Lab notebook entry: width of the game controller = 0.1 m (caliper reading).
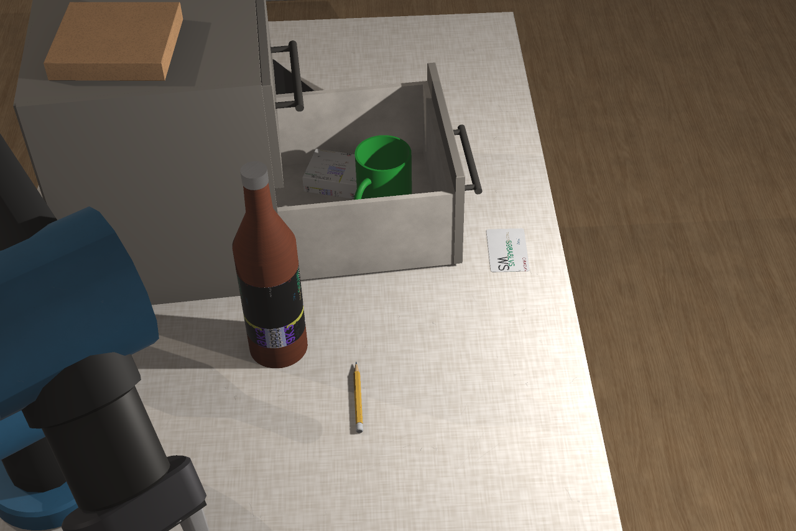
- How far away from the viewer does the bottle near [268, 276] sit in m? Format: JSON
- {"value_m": 1.3}
